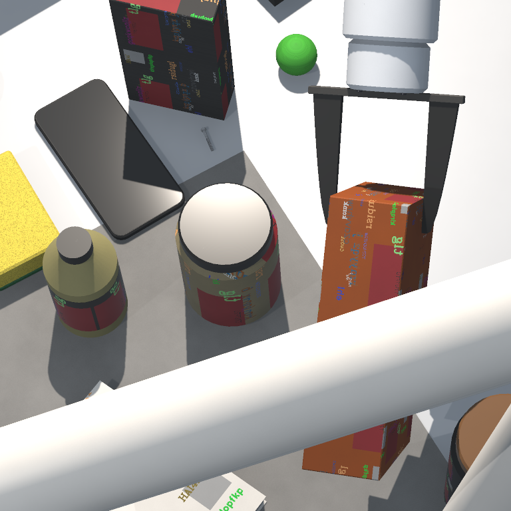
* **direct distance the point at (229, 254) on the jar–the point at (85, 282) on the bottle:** 0.4 ft.
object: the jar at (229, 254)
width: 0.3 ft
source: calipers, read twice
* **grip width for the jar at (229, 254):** 0.3 ft.
